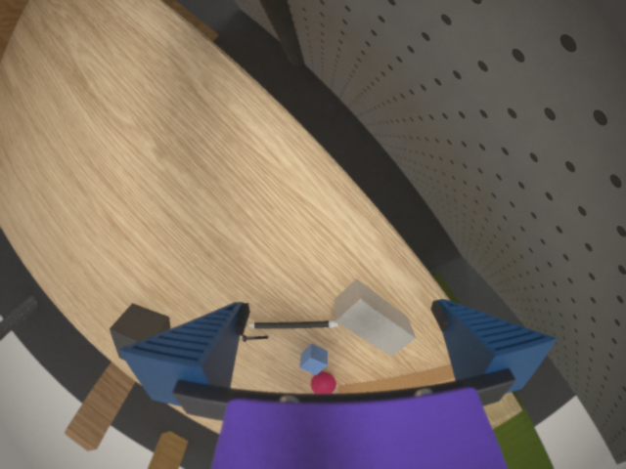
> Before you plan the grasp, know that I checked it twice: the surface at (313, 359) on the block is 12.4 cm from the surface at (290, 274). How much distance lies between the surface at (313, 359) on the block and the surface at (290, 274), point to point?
The stated value is 12.4 cm.
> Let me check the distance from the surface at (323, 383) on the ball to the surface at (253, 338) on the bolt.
12.1 cm
